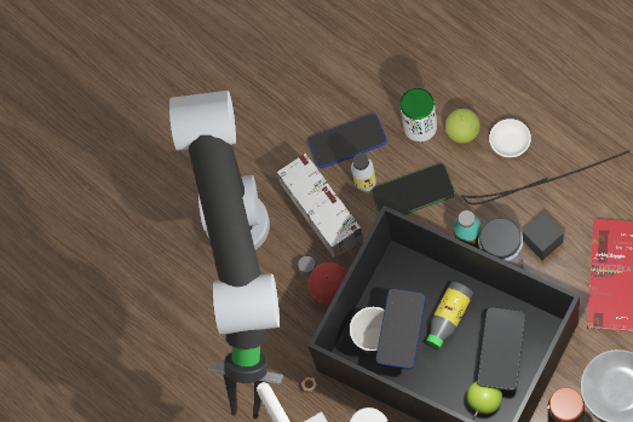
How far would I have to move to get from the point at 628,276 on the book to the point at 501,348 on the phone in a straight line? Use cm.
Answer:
roughly 29 cm
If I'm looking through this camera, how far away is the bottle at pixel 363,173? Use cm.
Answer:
391 cm, roughly.
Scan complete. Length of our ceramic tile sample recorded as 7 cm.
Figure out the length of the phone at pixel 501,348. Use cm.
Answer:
I make the phone at pixel 501,348 about 15 cm.
